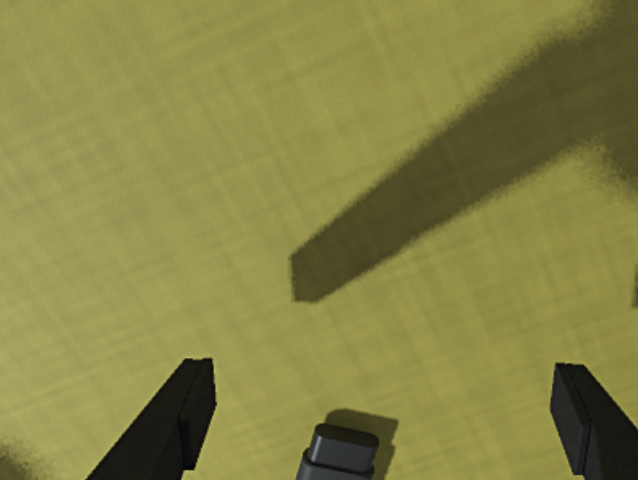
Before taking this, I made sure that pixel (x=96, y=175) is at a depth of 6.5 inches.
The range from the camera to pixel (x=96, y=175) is 6.5 inches.
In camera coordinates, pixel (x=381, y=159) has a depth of 6.2 inches.
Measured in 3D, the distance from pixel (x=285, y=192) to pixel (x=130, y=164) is 1.4 inches.
